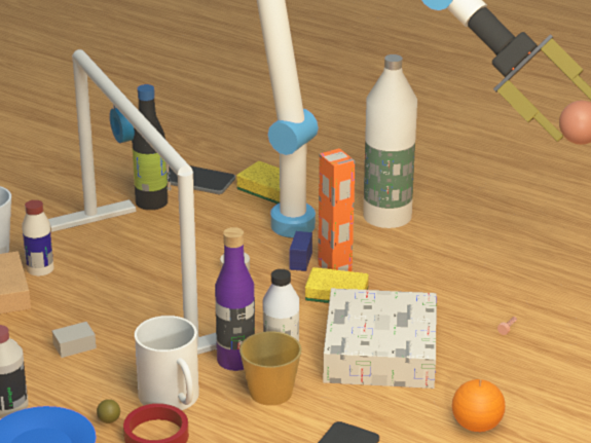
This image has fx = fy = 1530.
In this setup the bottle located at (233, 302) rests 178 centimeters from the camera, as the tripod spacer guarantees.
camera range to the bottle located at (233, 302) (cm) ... 178
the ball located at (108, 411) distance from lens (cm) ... 173
